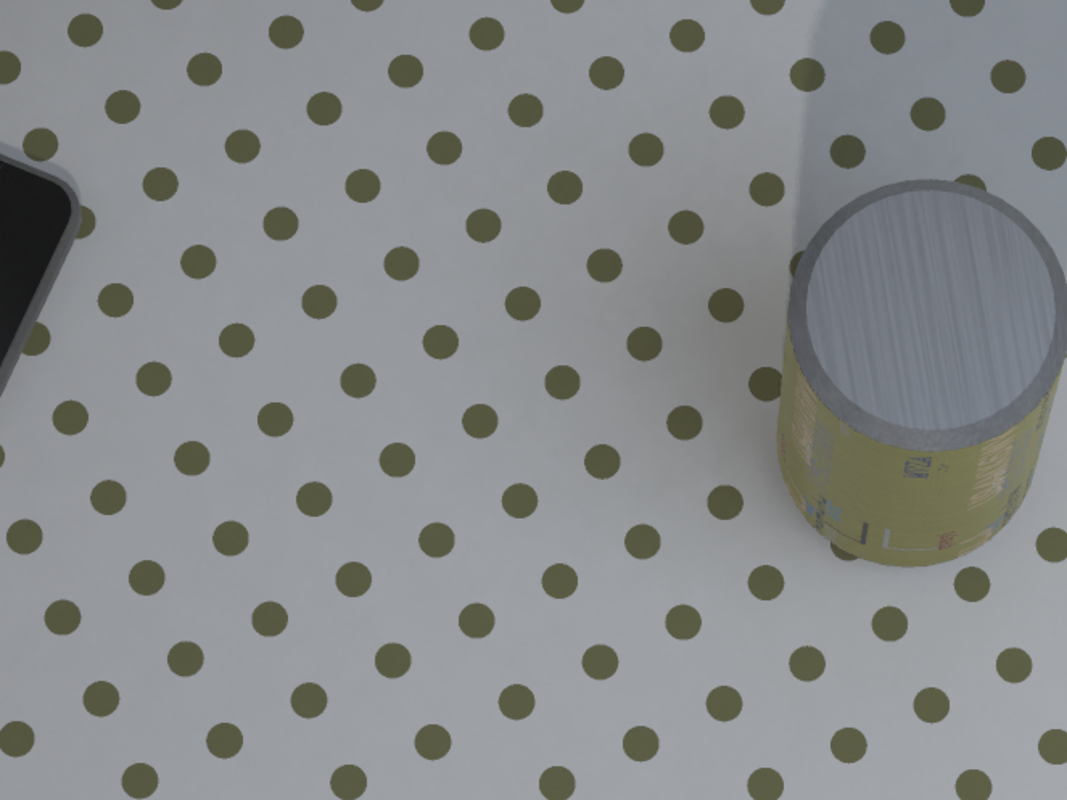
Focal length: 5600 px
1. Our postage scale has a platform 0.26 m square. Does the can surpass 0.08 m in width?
no
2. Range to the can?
The can sits about 1.3 m away.
